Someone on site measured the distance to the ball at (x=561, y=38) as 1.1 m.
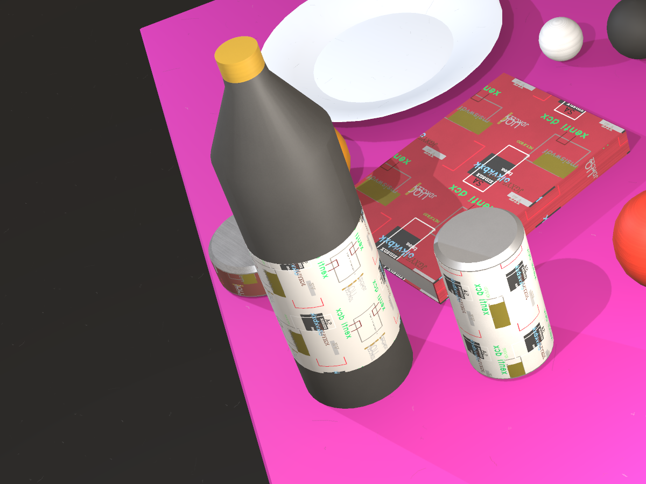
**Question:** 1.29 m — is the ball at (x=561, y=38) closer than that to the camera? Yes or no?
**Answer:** yes

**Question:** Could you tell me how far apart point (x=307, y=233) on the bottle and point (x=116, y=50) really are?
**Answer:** Straight line: 1.834 m.

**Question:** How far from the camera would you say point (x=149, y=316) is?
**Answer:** It's 2.141 m away.

